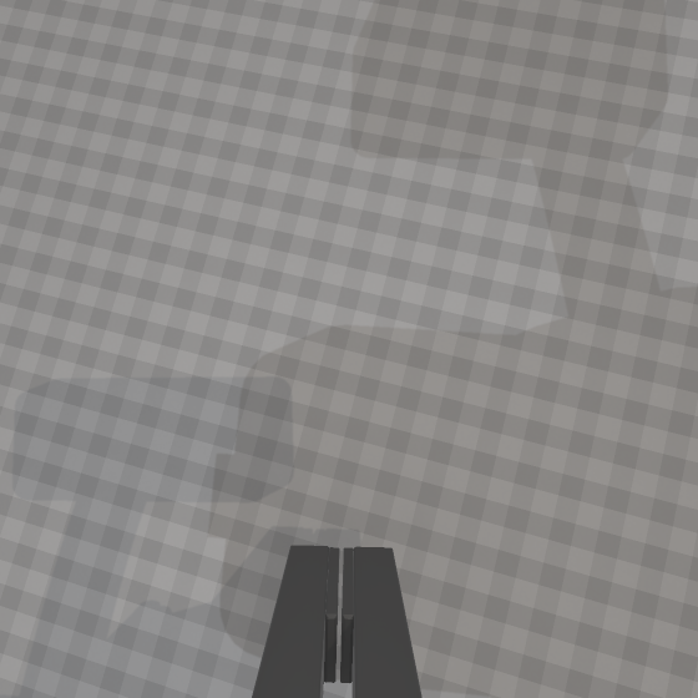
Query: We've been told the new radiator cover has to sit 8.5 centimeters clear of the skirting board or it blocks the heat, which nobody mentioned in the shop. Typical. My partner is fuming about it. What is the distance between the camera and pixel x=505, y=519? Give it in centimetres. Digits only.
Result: 13.2
